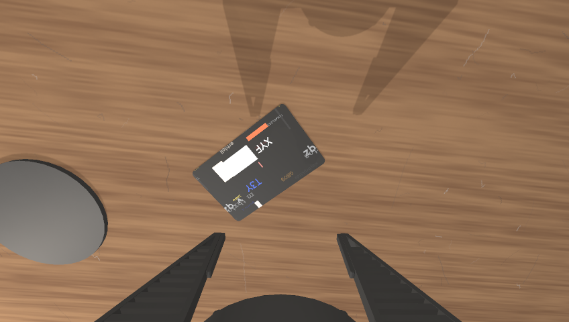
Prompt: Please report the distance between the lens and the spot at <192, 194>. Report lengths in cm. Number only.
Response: 18.2

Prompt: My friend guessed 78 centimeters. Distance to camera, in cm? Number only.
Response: 18.2

